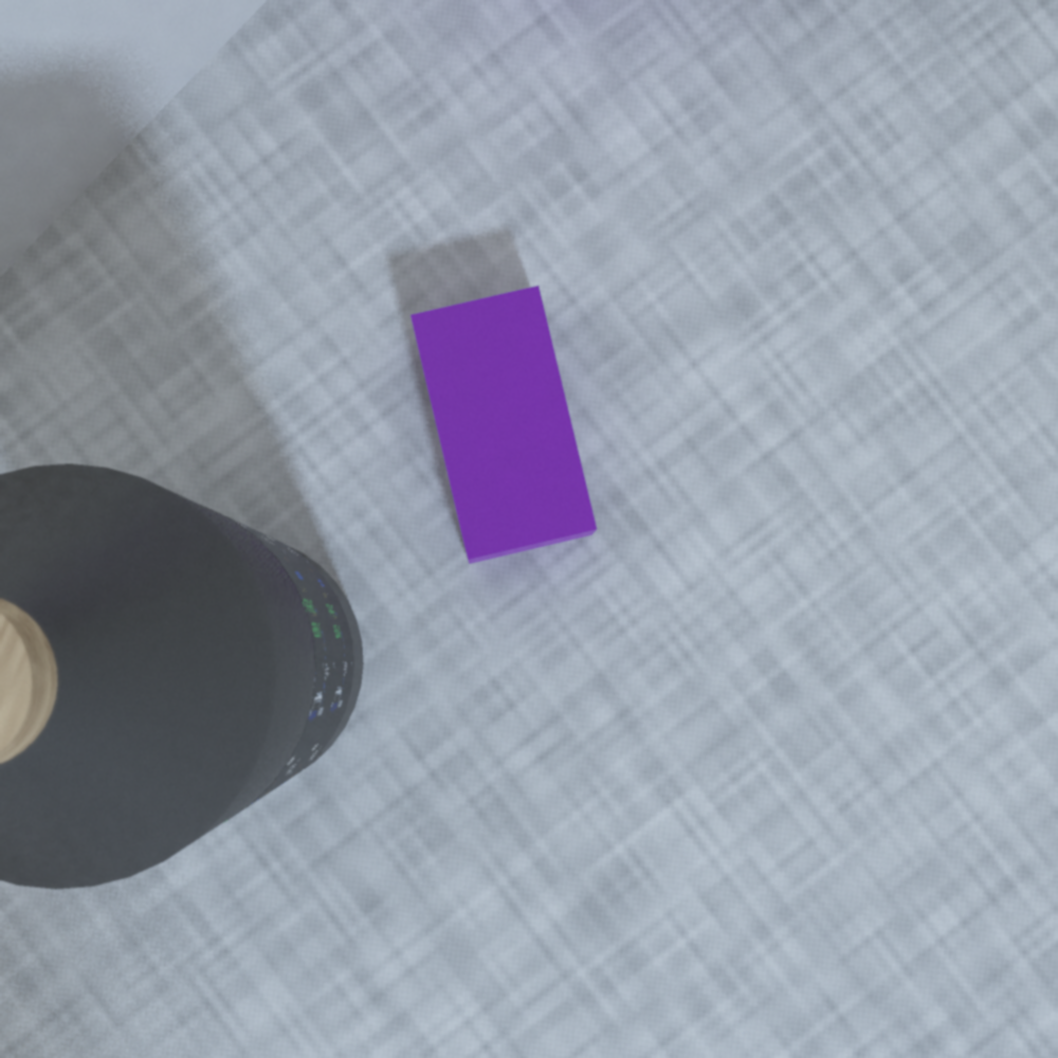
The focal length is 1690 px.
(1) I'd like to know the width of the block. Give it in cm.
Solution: 4.3 cm
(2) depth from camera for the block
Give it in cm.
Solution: 55.9 cm
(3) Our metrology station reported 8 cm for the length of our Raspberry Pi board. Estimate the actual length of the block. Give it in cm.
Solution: 8.5 cm
